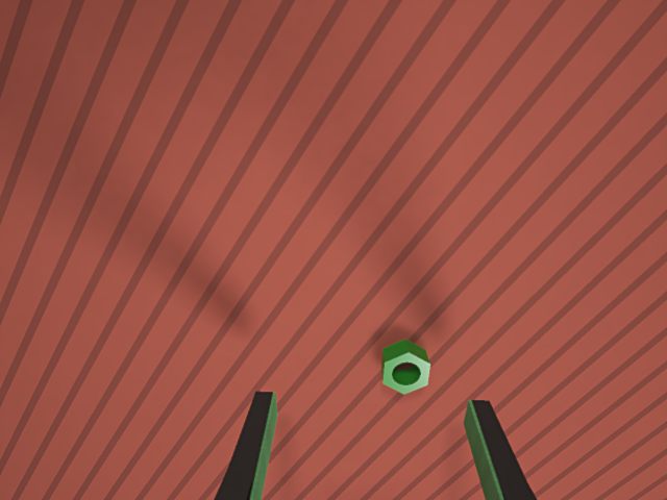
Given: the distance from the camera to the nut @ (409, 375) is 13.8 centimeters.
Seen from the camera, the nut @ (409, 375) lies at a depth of 13.8 centimeters.
